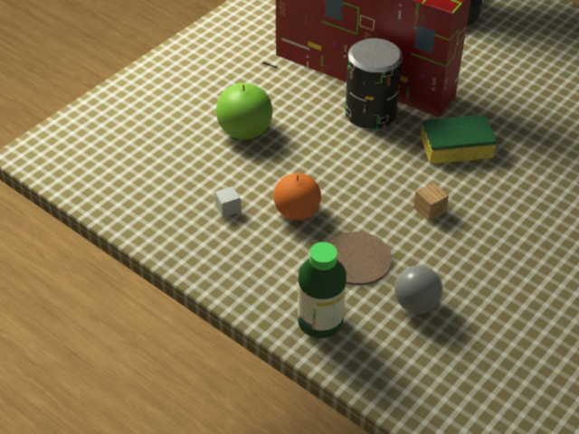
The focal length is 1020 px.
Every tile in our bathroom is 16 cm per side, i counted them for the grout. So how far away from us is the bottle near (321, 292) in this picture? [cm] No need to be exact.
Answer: 113 cm
